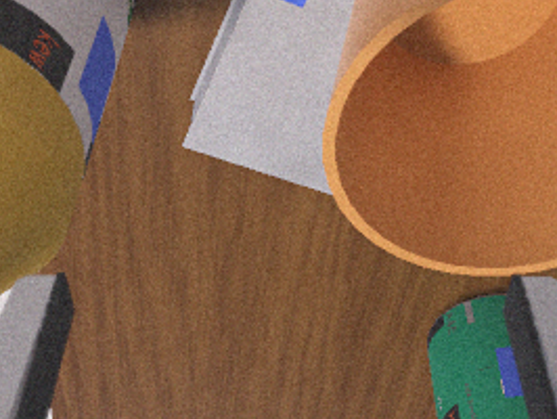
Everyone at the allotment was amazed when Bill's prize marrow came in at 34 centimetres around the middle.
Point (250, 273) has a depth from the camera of 38 centimetres.
